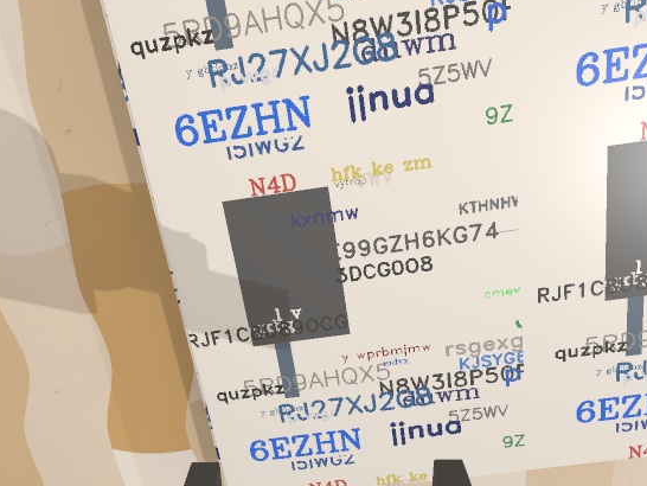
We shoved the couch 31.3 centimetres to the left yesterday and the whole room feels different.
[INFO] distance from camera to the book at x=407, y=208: 14.5 centimetres
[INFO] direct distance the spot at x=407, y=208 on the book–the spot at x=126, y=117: 7.4 centimetres
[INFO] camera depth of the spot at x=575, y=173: 14.2 centimetres
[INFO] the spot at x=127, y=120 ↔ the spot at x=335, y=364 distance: 8.3 centimetres
